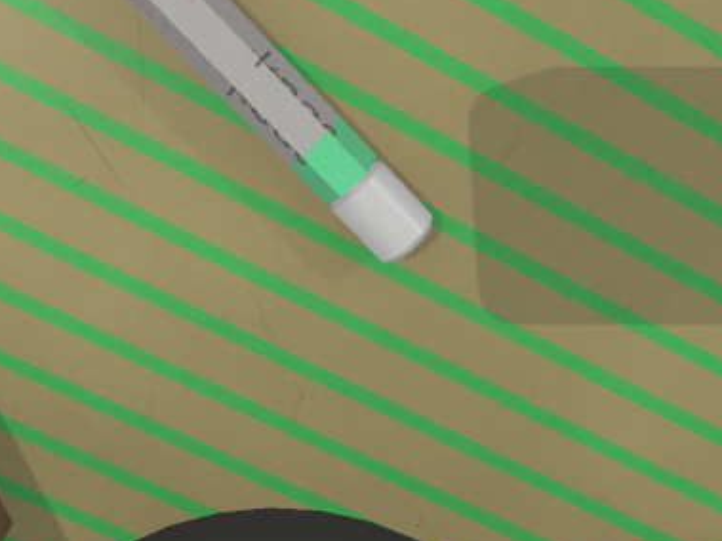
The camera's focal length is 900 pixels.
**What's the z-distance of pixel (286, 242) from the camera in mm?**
148

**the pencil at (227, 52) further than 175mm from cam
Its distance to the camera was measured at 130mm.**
No.

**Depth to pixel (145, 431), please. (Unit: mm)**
153

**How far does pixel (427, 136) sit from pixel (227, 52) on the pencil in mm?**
35

